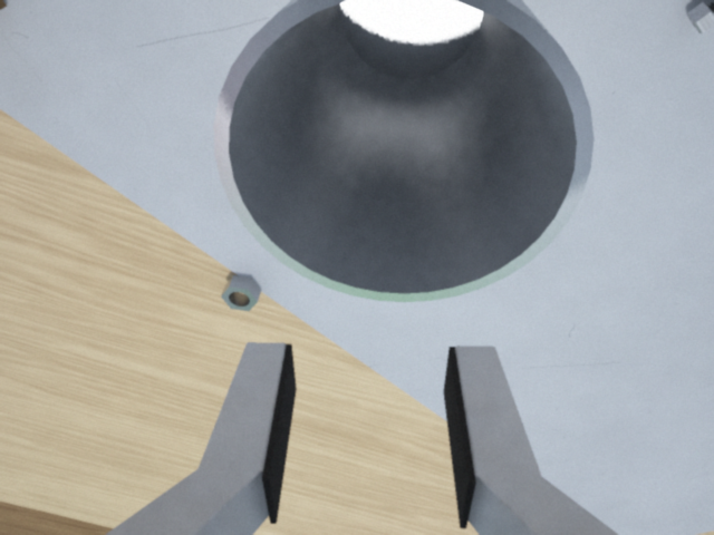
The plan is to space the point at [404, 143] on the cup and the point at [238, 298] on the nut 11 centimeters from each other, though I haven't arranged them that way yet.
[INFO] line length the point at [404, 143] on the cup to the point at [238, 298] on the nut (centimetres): 14
